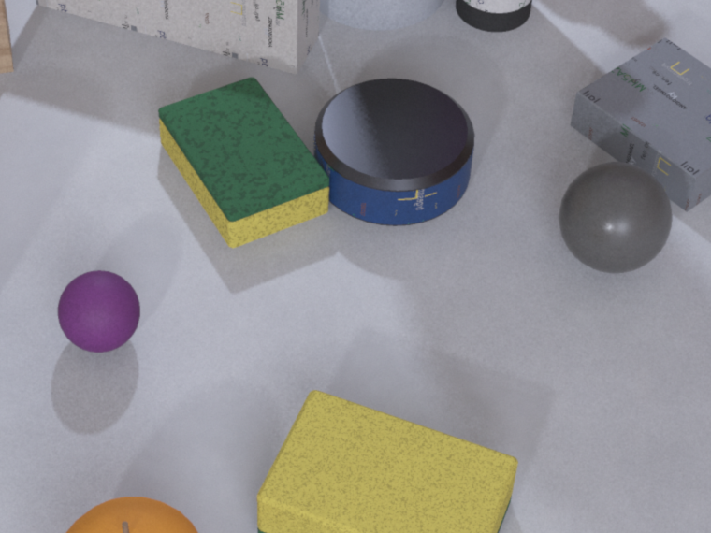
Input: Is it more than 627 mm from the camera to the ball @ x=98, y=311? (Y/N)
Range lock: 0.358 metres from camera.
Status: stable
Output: N.
